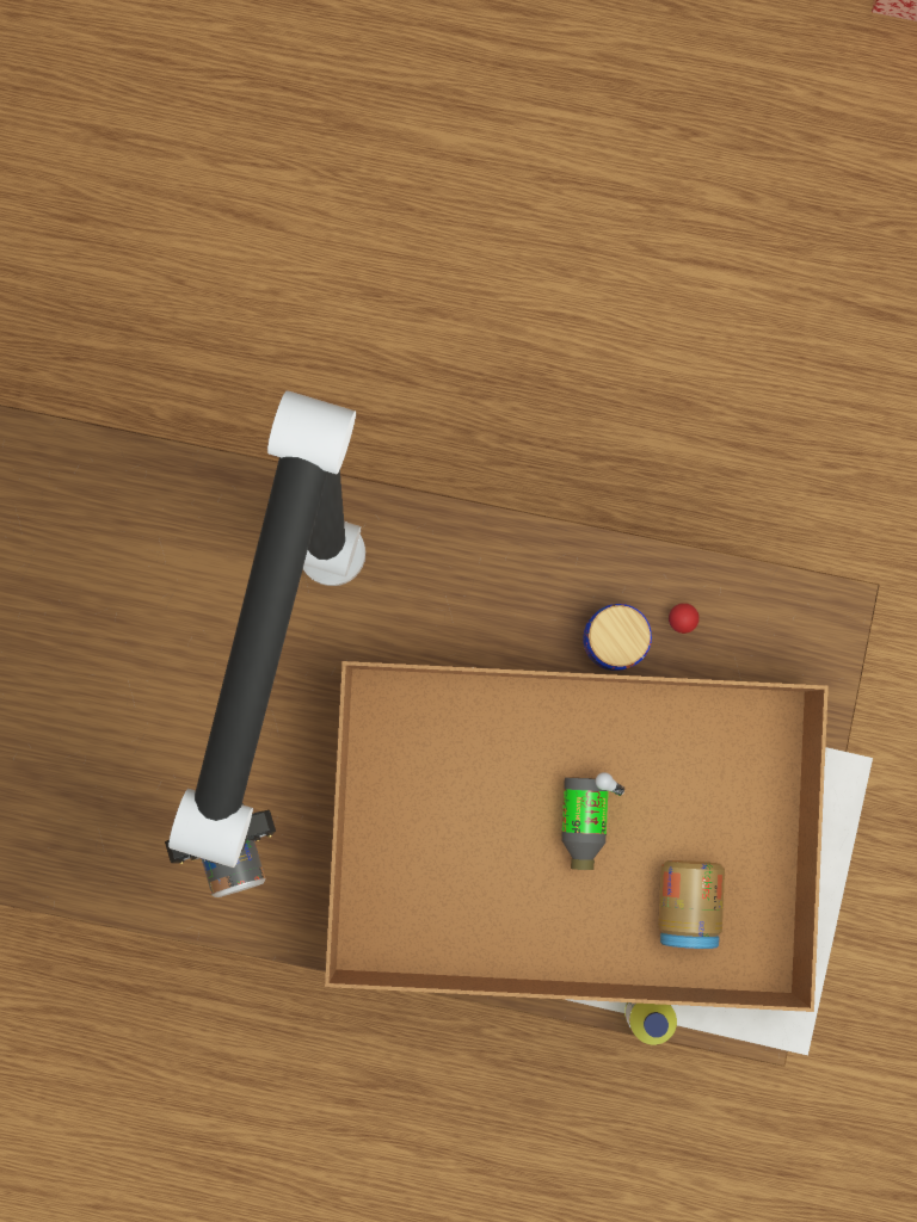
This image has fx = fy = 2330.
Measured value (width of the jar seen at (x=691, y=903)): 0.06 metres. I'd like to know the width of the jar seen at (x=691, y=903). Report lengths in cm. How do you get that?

True span ≈ 6.0 cm, as given
So the width is 6.0 cm.
